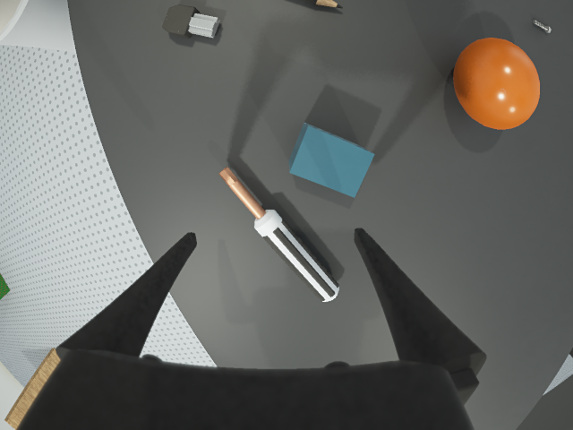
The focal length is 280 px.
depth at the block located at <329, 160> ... 14 cm
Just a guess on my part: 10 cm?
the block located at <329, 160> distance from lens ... 14 cm
